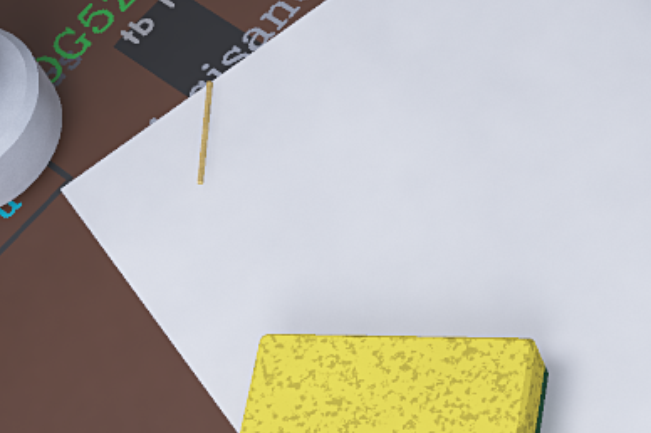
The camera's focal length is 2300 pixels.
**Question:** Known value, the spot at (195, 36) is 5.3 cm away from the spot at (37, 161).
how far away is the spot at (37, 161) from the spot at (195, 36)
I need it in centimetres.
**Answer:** 5.3 cm

